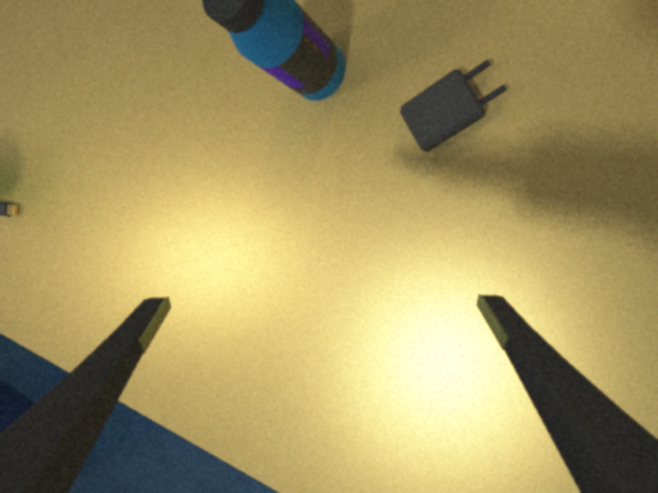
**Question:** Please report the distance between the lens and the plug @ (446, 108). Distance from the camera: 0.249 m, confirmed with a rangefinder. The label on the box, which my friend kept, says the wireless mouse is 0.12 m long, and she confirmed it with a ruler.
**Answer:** 0.249 m

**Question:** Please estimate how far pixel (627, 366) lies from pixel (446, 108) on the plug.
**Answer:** about 0.181 m

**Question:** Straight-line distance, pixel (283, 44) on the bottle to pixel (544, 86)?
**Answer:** about 0.156 m

